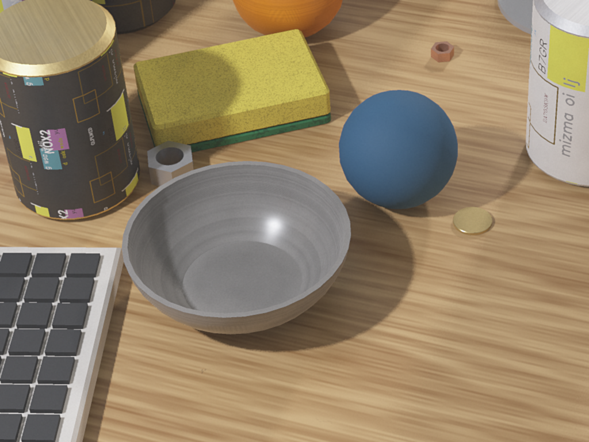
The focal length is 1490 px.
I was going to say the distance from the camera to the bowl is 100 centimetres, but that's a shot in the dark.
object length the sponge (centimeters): 11
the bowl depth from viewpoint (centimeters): 82.7
